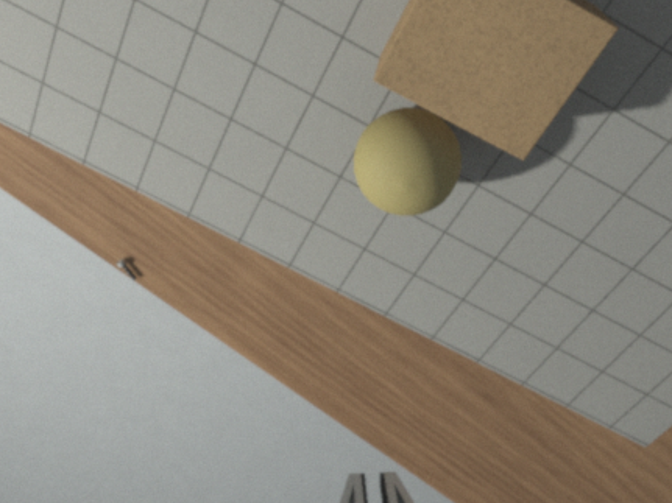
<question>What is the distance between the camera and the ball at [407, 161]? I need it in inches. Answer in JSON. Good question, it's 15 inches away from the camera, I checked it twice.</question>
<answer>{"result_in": 15}</answer>
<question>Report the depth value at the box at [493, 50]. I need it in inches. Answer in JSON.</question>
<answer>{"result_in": 13.7}</answer>
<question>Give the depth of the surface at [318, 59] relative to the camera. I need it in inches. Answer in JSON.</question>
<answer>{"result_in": 16.6}</answer>
